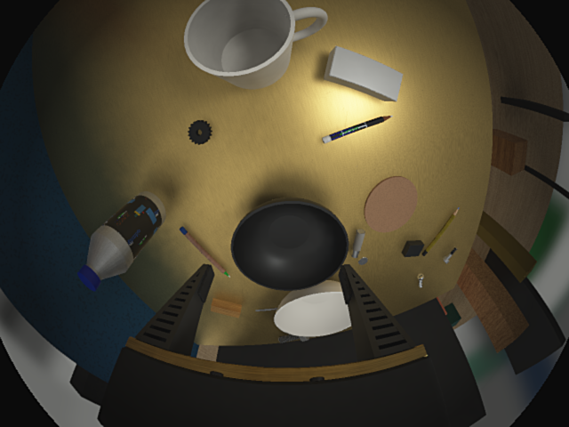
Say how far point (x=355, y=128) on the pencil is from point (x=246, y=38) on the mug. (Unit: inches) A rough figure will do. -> 7
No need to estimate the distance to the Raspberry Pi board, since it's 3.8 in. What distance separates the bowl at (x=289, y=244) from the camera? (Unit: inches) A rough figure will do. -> 12
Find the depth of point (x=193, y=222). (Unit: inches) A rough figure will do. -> 11
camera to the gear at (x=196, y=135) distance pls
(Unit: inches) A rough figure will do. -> 8
